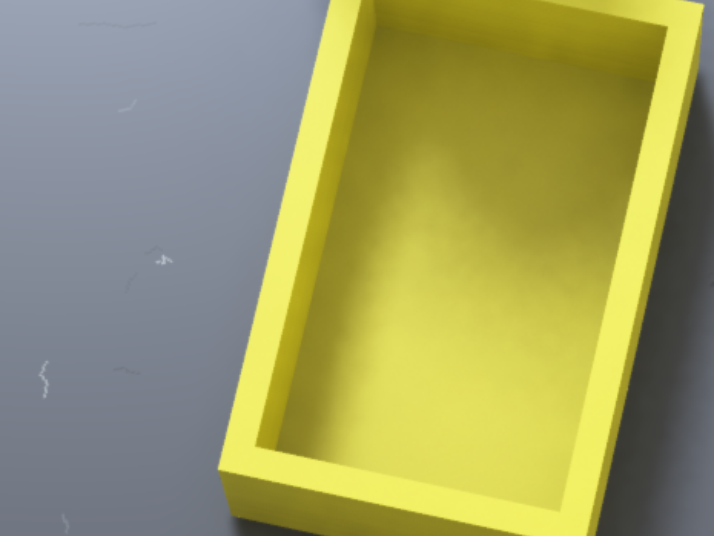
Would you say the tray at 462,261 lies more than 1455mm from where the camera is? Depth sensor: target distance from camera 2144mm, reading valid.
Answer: Yes.
